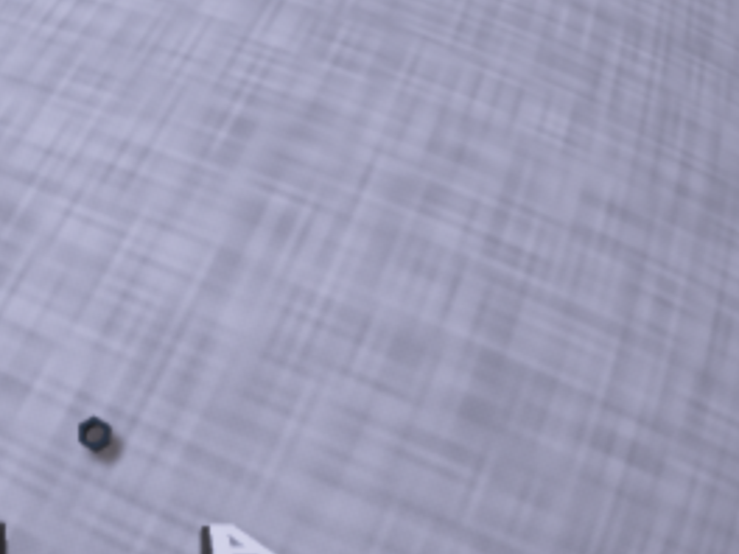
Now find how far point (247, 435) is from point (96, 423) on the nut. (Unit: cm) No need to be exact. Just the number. 5
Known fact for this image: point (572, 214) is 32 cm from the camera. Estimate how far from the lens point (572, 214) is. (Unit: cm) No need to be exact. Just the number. 32
